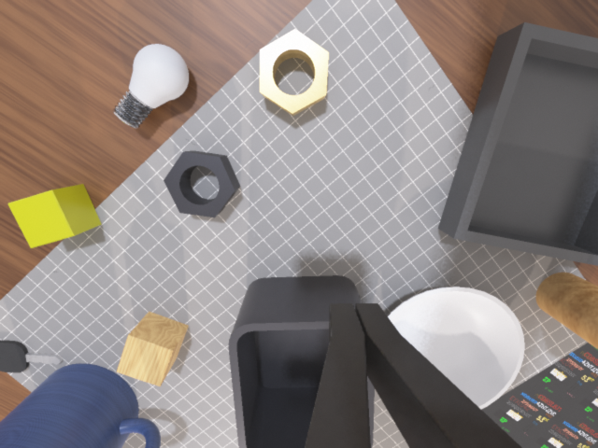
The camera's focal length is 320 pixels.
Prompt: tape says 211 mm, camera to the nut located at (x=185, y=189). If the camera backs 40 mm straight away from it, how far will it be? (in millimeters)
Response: 251 mm.

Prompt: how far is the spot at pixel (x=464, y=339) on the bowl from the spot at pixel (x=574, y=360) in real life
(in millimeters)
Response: 1305 mm.

